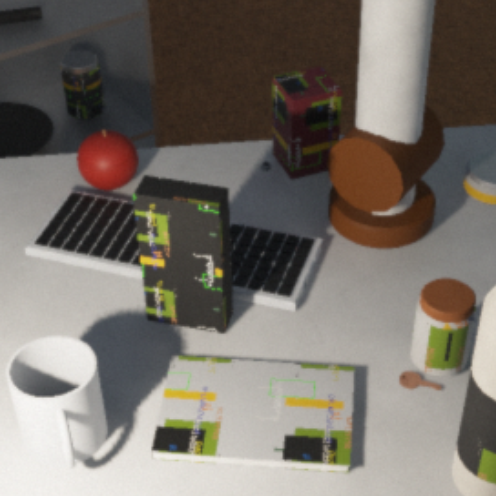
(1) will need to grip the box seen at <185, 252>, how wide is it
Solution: 10.3 cm
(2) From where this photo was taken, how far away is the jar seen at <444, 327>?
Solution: 112.4 cm
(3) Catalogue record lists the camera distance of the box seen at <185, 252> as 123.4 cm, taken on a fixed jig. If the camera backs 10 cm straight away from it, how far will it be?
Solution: 133.4 cm
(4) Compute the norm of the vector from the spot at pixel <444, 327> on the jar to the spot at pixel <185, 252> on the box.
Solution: 31.5 cm
